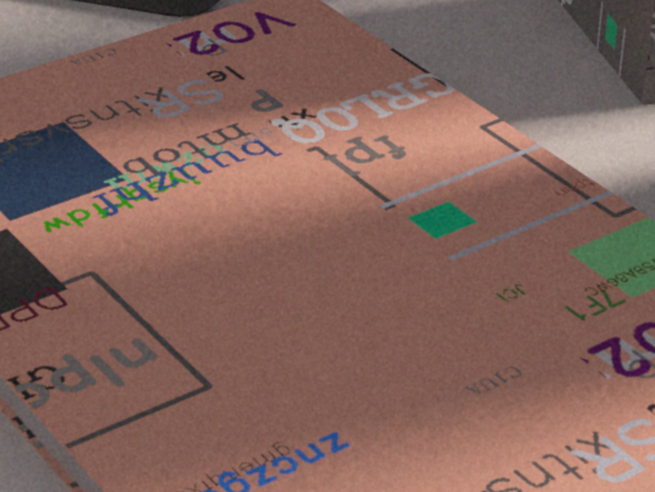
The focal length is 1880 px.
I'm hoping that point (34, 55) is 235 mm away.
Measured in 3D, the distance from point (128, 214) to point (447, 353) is 83 mm.
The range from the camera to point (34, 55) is 492 mm.
